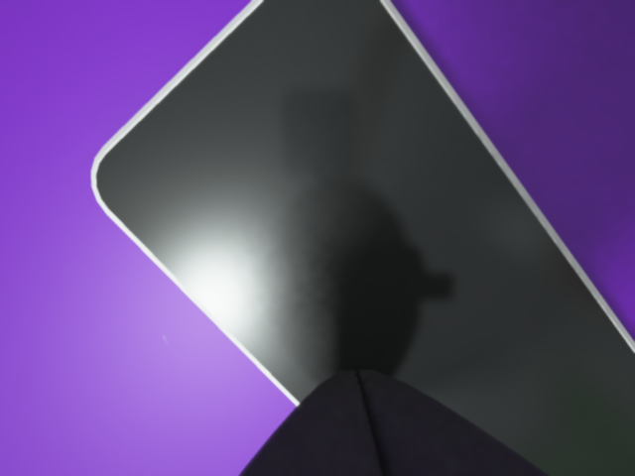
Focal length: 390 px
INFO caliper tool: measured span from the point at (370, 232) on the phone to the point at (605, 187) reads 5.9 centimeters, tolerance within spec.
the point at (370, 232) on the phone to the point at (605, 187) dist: 5.9 centimeters
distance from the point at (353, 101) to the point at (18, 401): 12.1 centimeters
